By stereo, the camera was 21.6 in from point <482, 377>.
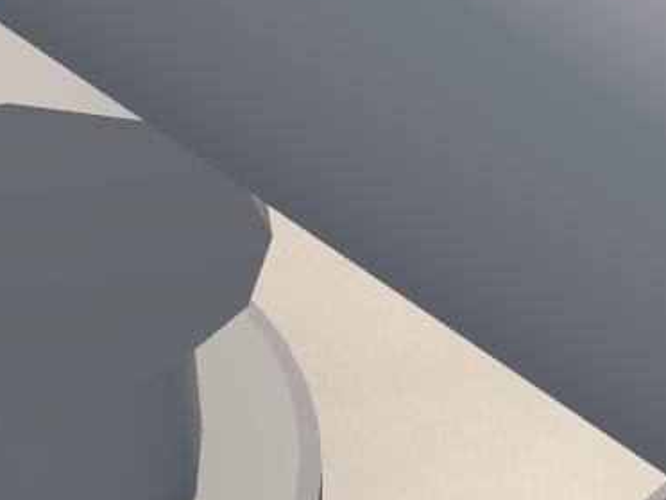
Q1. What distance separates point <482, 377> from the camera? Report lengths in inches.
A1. 21.6 in.

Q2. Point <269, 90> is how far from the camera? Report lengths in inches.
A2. 7.2 in.

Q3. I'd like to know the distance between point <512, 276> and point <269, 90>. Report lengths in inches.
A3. 0.8 in.

